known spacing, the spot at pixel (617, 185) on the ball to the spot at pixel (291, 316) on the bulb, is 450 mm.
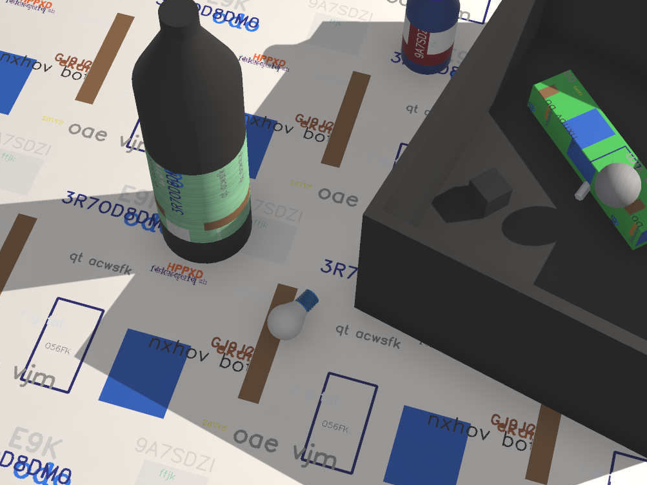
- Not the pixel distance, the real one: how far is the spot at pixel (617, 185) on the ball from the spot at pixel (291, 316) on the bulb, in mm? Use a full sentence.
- In the real scene, the spot at pixel (617, 185) on the ball and the spot at pixel (291, 316) on the bulb are separated by 450 mm, point to point.
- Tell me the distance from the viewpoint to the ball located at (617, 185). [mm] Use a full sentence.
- Relative to the camera, the ball located at (617, 185) sits at a depth of 1500 mm.
